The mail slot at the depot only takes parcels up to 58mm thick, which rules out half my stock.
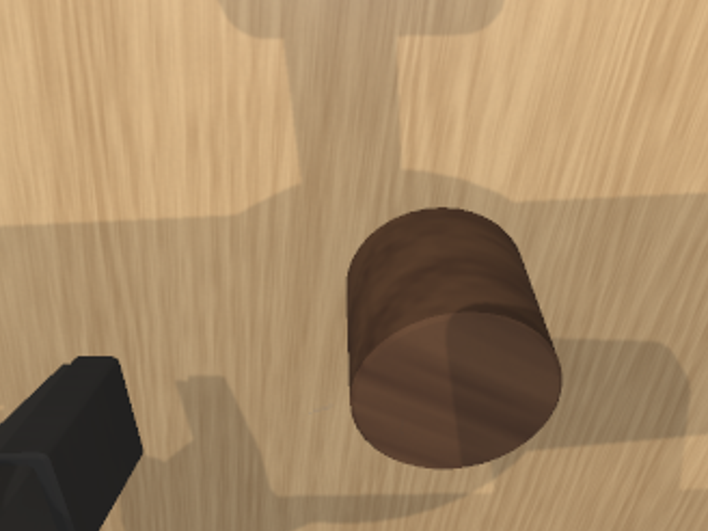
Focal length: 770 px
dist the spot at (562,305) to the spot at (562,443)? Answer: about 39mm
